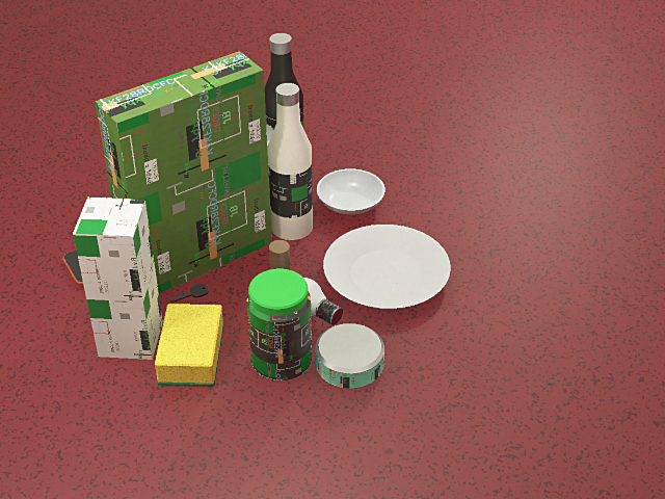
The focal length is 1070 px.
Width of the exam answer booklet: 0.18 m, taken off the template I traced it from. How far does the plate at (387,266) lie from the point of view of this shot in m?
Roughly 1.47 m.

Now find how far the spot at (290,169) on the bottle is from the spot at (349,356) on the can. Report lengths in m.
Roughly 0.29 m.

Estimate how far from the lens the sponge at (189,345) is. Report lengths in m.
Roughly 1.31 m.

